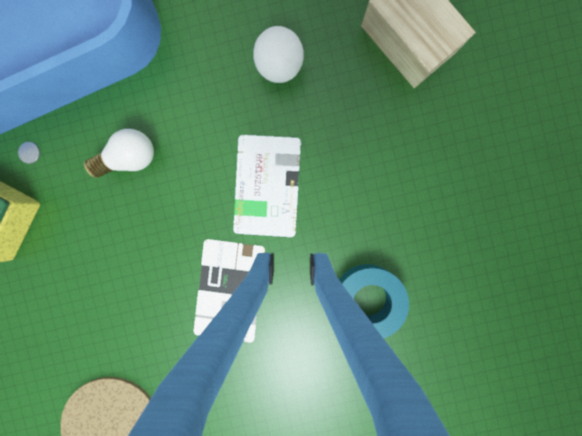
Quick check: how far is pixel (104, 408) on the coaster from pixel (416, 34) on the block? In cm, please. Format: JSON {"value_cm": 40.9}
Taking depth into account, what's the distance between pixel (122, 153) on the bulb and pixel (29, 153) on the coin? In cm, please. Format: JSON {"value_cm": 10.8}
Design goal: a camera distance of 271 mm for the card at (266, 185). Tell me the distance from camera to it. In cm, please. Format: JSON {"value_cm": 26.7}
